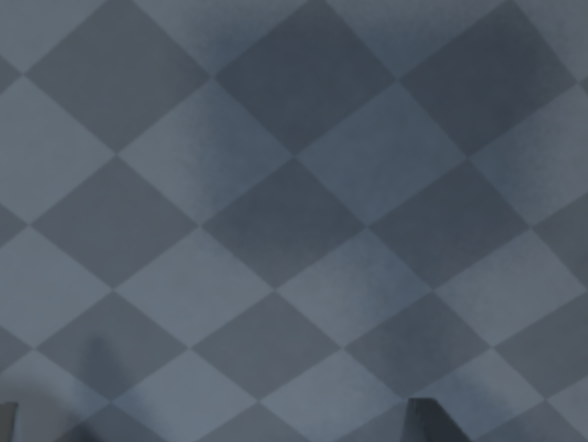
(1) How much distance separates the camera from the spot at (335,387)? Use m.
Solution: 0.186 metres
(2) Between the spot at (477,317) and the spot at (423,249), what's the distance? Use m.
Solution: 0.021 metres
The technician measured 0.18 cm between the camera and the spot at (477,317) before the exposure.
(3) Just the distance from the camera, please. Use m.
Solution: About 0.18 metres, going by the photo. Is 0.18 cm a typo?
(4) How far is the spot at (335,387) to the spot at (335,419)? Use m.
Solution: 0.009 metres
